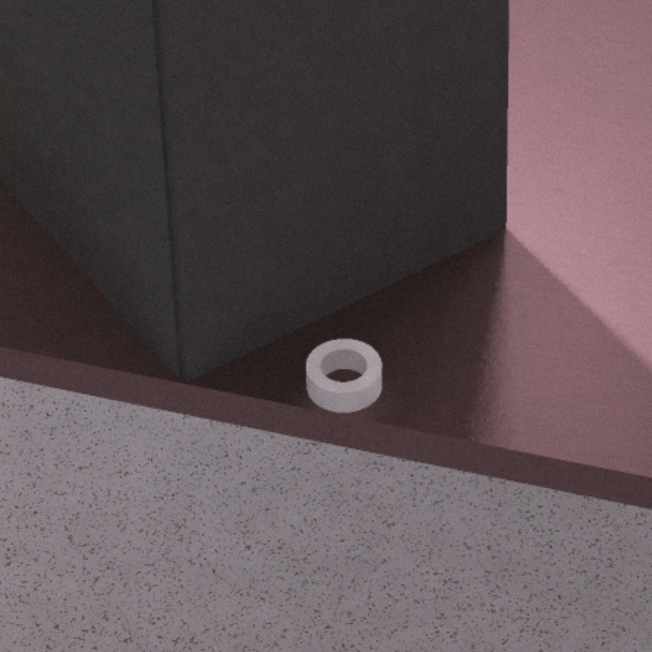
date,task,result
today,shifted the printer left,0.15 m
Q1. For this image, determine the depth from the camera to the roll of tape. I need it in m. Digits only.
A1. 2.18

